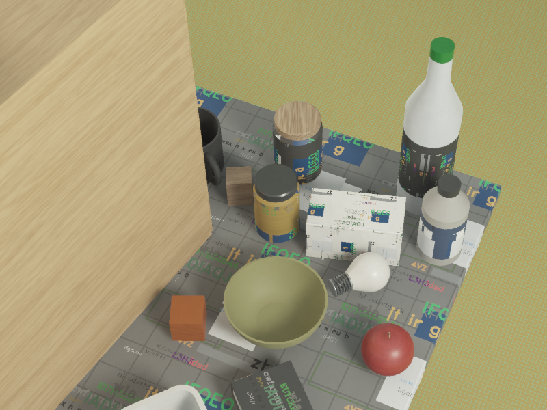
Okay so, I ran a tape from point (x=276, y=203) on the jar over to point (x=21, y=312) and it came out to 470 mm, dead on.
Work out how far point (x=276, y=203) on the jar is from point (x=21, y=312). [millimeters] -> 470 mm
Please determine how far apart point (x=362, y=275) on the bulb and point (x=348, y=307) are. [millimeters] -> 63 mm
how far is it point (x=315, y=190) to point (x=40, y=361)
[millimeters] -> 519 mm
